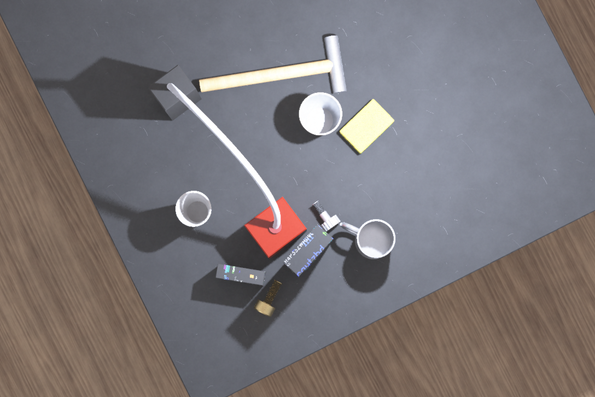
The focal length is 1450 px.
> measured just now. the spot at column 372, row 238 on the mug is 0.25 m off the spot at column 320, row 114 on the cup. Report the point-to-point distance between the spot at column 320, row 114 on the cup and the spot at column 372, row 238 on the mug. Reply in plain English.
It's 0.25 m, as stated.
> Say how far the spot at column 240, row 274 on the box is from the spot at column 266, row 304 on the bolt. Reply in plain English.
0.08 m
